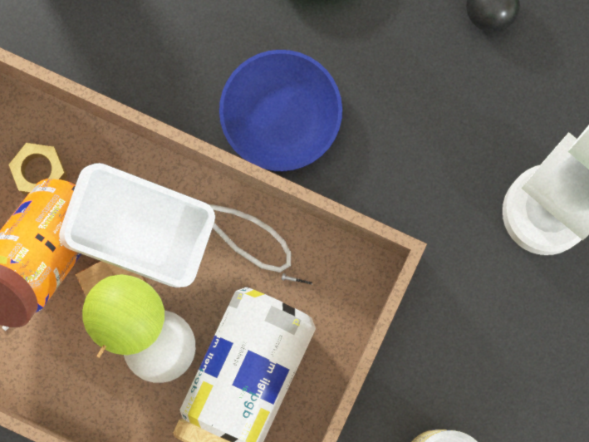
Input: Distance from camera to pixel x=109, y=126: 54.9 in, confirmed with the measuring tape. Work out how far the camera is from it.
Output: The range from the camera to pixel x=109, y=126 is 54.9 in.
